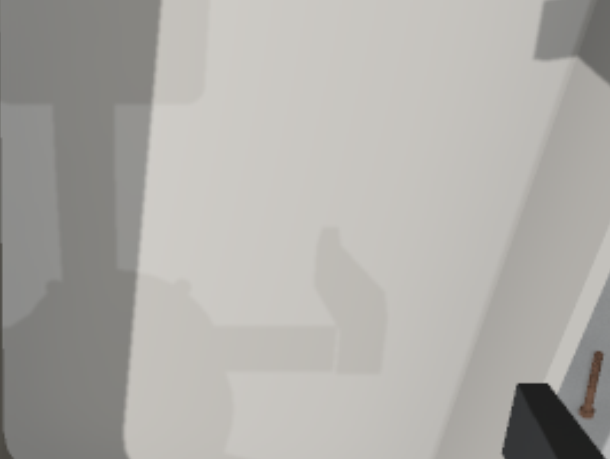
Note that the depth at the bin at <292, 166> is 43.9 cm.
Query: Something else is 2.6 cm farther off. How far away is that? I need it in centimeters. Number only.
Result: 46.5
